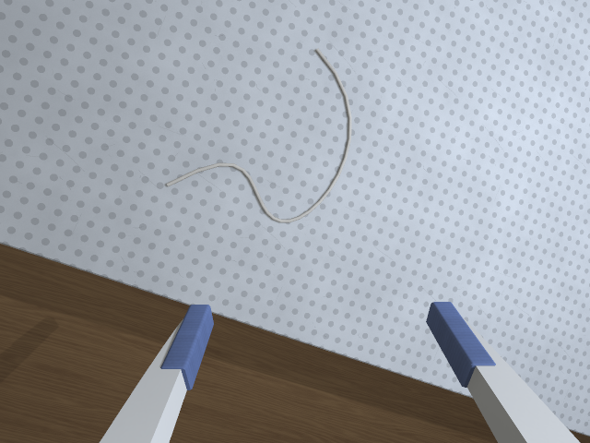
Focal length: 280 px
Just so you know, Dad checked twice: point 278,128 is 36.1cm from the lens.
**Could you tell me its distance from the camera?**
36.1cm

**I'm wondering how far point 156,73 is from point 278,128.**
about 15.9cm

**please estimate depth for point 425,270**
about 40.5cm

